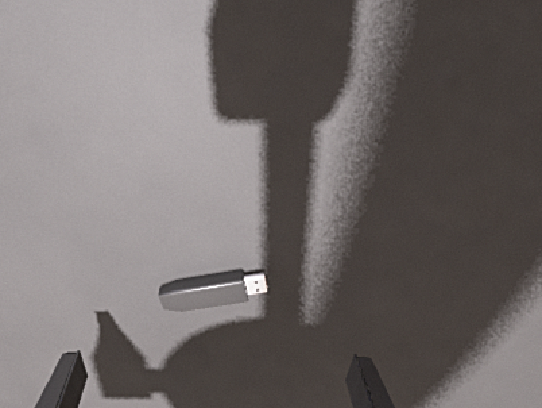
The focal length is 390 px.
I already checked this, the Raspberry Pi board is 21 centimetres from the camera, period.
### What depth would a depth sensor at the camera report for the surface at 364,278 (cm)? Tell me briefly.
Around 13.8 cm.

